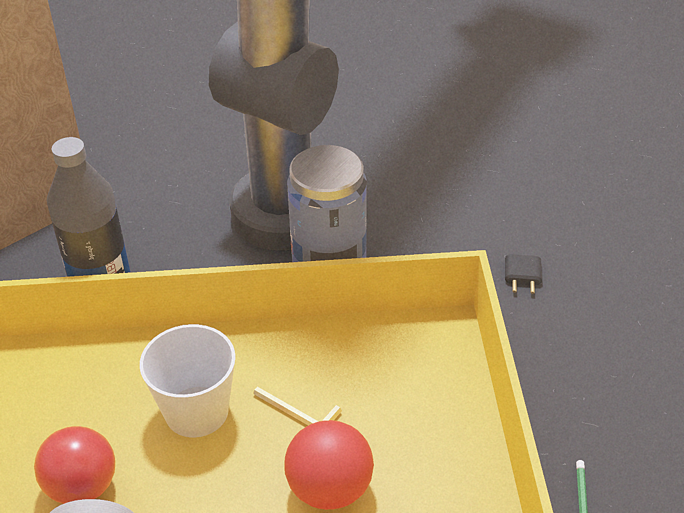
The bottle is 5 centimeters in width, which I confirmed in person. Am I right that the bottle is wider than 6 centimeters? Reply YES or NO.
NO

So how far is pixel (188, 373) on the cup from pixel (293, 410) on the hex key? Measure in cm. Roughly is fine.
9 centimeters

